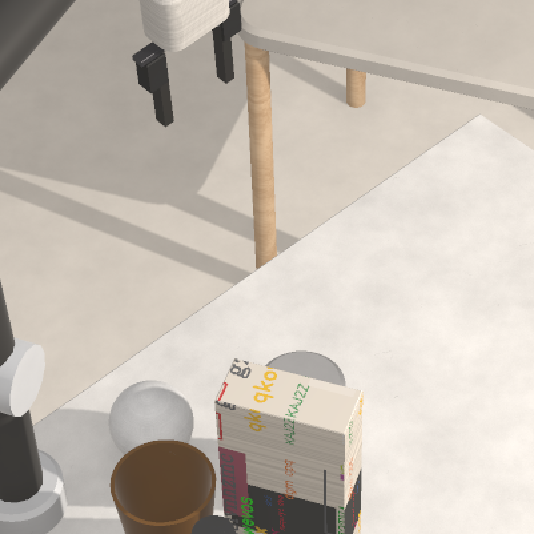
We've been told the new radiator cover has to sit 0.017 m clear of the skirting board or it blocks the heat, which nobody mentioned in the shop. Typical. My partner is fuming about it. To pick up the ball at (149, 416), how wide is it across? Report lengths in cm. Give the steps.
Depth ~ 146.8 cm
Edges: (109, 422), (189, 407)
Span in the image = sqrt((189 - 109)**2 + (422 - 407)**2) = 81 px
Focal length ~ 1890 px
Actual span = depth * span in the image / focal length = 146.8 * 81 / 1890 = 6.3 cm
